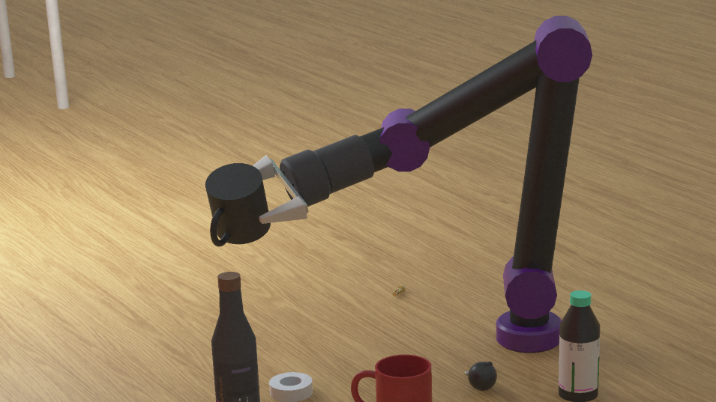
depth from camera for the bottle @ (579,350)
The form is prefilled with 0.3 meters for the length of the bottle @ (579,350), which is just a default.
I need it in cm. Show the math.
Physical size ≈ 16.3 cm
Edge pixels: (578, 401), (580, 290)
Apparent size = √((580 − 578)² + (401 − 290)²) = 111 px
Focal length ≈ 1530 px
Distance from the camera = focal length × physical size / apparent size = 1530 × 16.3 / 111 = 224.7 cm
